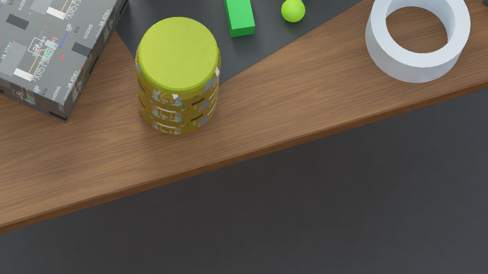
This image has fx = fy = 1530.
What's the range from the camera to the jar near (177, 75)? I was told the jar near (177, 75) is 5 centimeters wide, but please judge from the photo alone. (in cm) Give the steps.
True span ~ 8.5 cm
Edge pixels: (136, 75), (219, 75)
Apparent span = 219 - 136 = 83 px
Depth = focal length * true span / apparent span = 1530 * 8.5 / 83 = 156.7 cm
